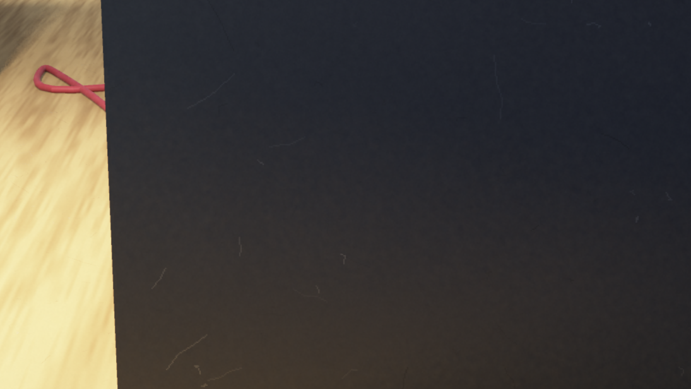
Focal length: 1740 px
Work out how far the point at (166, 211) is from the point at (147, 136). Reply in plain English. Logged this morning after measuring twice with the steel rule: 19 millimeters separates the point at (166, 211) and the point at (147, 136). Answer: It's 19 millimeters, as stated.
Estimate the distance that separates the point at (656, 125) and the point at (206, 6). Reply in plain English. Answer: It comes to 108 millimeters.
